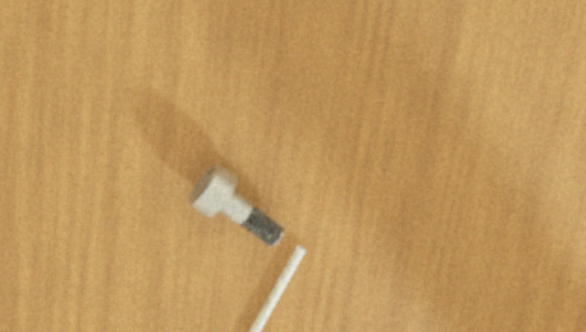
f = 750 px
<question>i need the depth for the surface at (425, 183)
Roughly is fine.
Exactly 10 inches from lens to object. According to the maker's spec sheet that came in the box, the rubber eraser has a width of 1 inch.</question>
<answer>10 inches</answer>
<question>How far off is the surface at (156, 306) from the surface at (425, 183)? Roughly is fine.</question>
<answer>4 inches</answer>
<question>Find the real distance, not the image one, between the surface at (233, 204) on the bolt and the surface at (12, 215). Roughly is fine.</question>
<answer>3 inches</answer>
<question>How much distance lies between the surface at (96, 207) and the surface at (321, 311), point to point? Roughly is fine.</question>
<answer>3 inches</answer>
